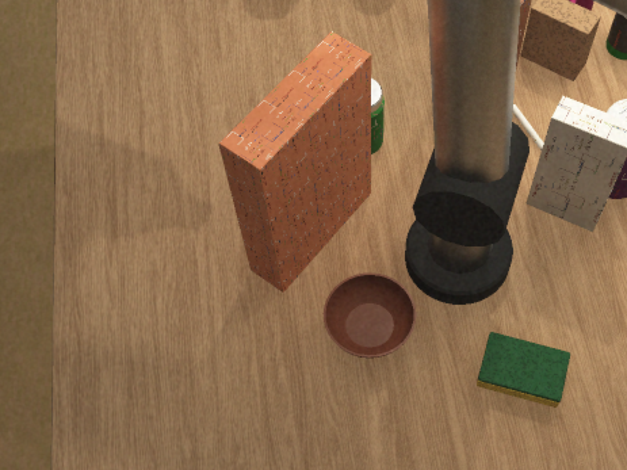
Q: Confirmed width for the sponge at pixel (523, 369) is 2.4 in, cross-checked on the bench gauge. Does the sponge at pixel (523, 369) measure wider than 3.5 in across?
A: no
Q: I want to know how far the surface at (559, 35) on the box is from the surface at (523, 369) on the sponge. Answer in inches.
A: 17.2
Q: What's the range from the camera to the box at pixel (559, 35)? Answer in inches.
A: 43.8
